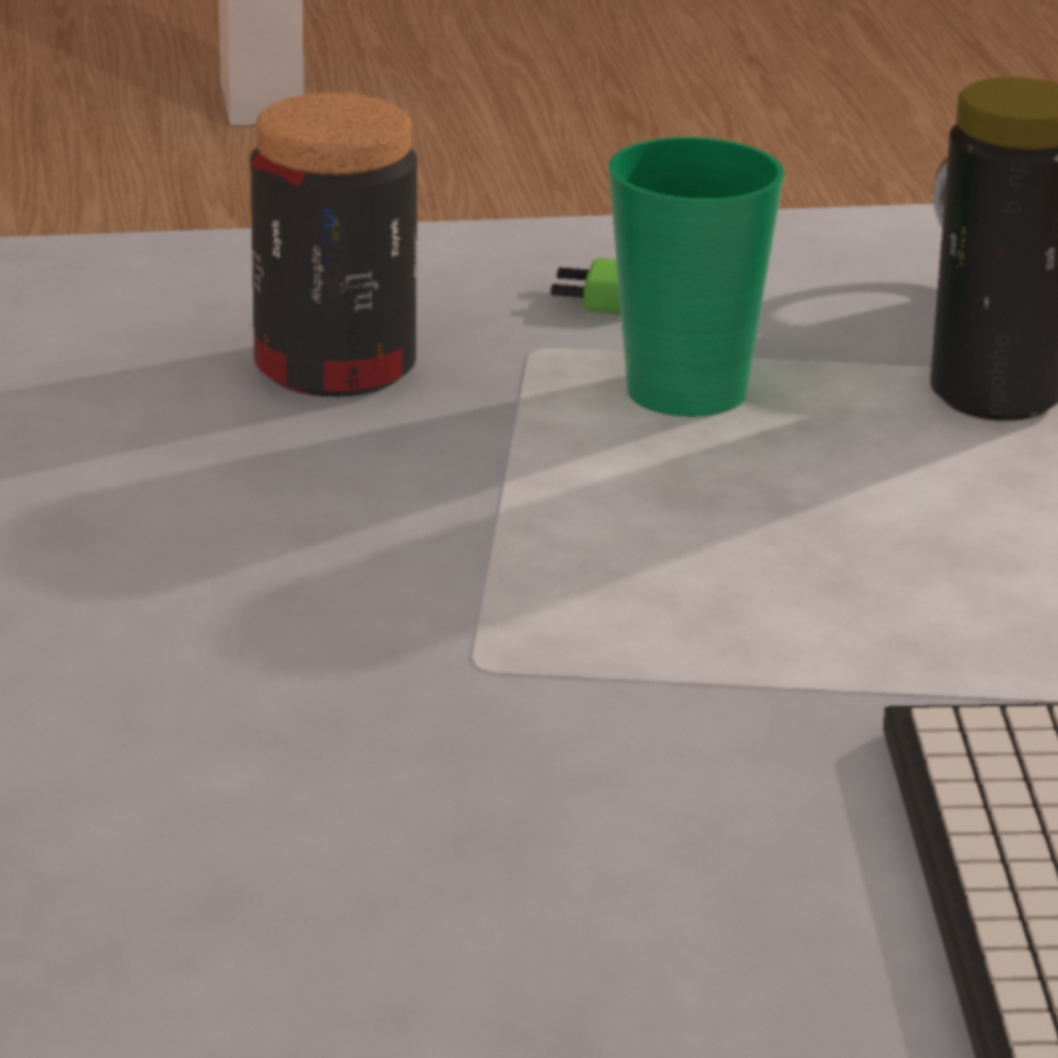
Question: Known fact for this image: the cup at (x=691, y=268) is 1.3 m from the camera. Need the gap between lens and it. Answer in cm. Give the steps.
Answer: Depth = 130.0 cm (given)
So the depth is 130.0 cm.
